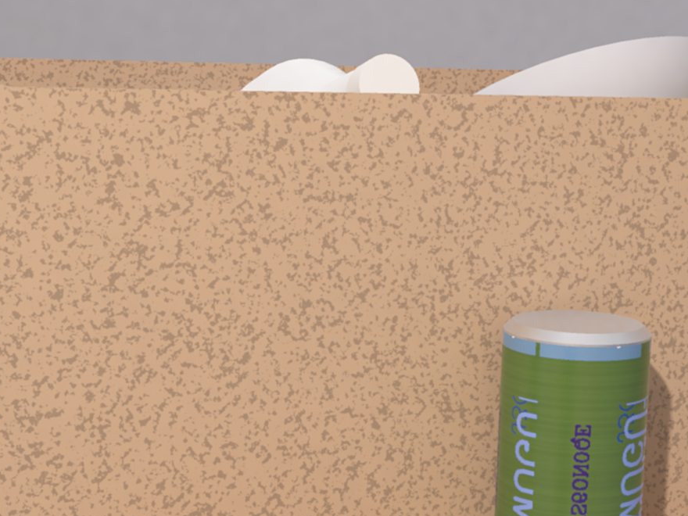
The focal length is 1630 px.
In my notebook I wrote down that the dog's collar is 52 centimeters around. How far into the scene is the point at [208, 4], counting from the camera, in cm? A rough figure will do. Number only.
357
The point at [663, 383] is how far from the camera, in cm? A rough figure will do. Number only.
79
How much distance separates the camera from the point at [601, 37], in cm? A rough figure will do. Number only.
337
